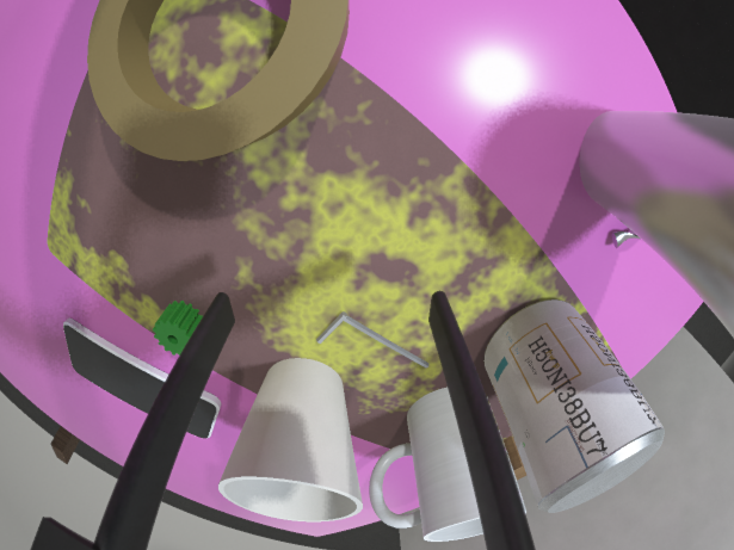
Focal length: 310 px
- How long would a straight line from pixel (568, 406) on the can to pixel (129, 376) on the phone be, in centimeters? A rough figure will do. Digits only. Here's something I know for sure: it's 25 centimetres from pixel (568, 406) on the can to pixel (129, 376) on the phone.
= 25
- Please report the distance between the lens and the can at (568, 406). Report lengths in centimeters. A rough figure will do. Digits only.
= 10
